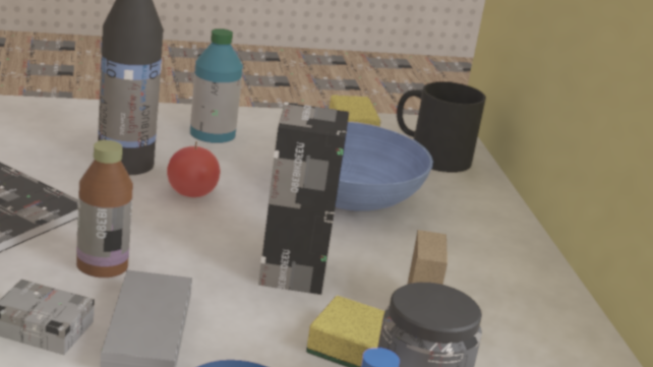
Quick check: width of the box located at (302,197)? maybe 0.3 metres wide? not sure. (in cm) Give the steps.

Distance ≈ 119.8 cm
Opposite edges: (269, 193), (335, 203)
Span in the image = √((335 − 269)² + (203 − 193)²) = 67 px
Focal length ≈ 1140 px
Actual span = distance × span in the image ÷ focal length = 119.8 × 67 ÷ 1140 = 7.0 cm
